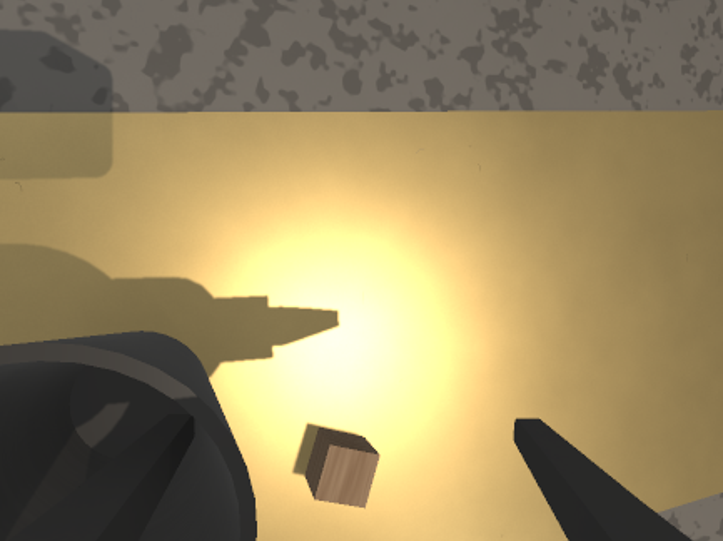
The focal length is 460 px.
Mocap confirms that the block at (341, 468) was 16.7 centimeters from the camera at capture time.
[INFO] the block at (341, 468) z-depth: 16.7 centimeters.
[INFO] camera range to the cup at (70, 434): 15.2 centimeters.
